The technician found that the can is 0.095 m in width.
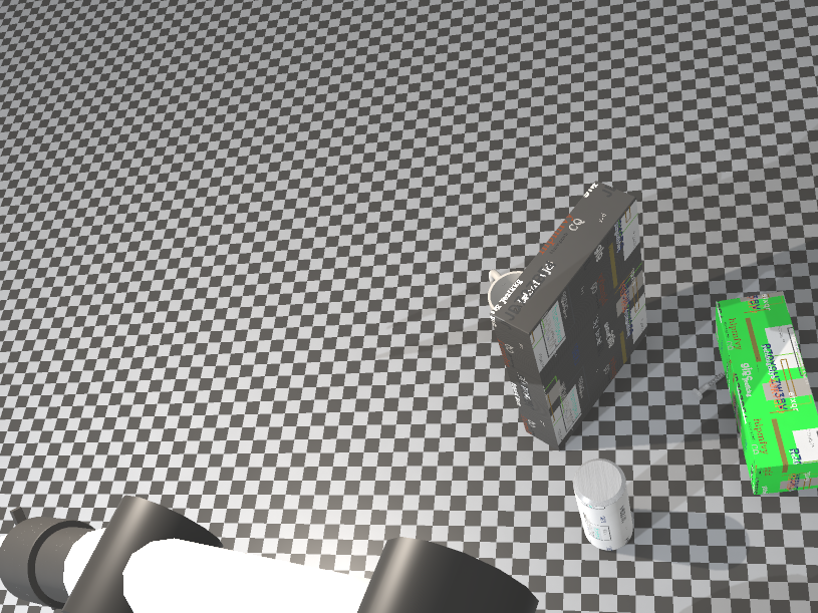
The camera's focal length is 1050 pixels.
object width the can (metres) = 0.095
